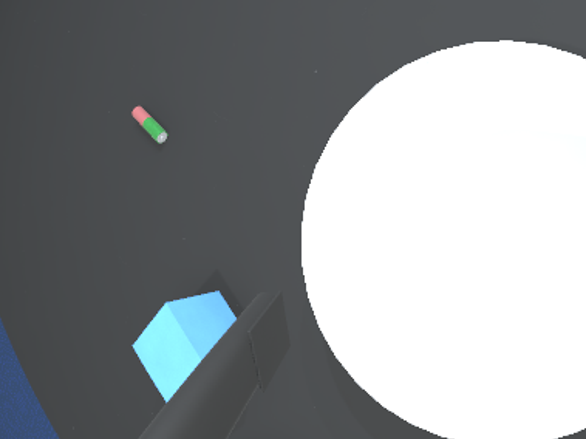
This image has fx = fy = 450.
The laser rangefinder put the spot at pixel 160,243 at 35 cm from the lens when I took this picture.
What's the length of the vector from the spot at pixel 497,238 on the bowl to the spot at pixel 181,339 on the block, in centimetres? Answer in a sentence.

The vector from the spot at pixel 497,238 on the bowl to the spot at pixel 181,339 on the block has a length of 19.6 cm.

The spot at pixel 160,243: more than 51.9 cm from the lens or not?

No

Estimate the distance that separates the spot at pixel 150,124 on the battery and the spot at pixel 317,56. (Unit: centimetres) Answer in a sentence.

The Euclidean distance from the spot at pixel 150,124 on the battery to the spot at pixel 317,56 measures 14.8 cm.

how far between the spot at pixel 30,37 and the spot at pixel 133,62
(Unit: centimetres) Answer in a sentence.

The segment joining the spot at pixel 30,37 and the spot at pixel 133,62 has a length of 27.3 cm.

